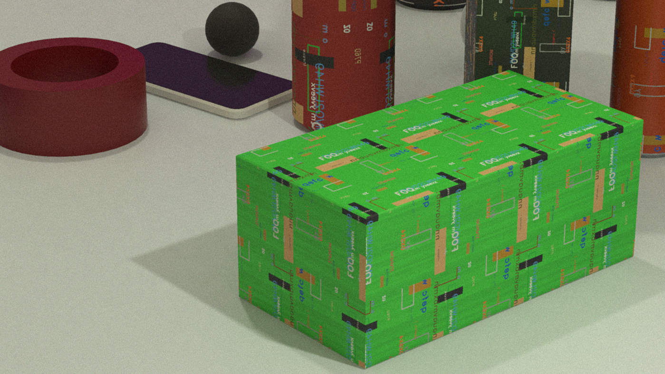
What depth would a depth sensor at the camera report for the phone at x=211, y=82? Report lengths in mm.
1389
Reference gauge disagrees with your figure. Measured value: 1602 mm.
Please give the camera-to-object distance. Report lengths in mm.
1602
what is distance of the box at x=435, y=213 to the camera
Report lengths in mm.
1157
